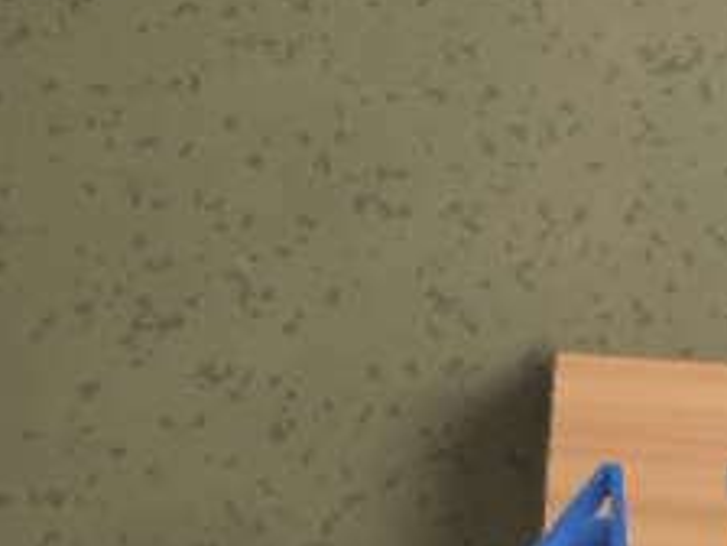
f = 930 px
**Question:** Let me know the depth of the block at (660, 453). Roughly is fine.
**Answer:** 21 centimeters

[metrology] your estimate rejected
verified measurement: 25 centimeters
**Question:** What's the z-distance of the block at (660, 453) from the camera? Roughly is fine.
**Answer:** 25 centimeters

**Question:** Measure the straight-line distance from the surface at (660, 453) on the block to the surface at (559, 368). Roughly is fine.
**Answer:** 4 centimeters

